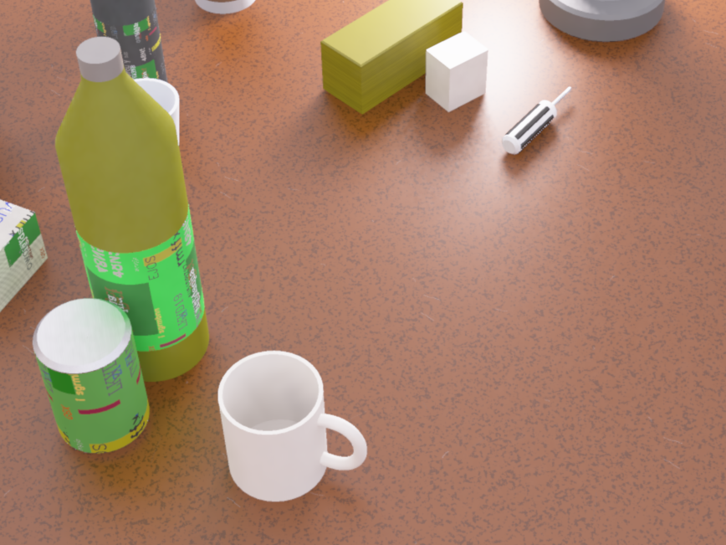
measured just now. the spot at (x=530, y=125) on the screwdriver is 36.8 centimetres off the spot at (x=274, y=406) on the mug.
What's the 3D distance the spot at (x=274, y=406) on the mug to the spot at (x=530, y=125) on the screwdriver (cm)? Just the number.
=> 36.8
